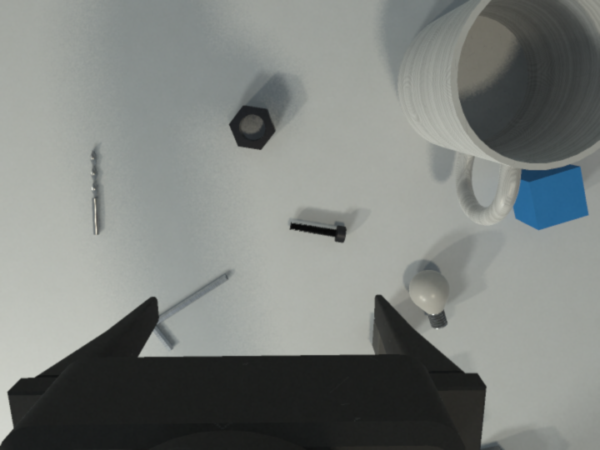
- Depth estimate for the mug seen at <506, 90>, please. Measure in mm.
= 310
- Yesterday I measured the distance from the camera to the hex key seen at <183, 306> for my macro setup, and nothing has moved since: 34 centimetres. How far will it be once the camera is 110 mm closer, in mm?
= 230
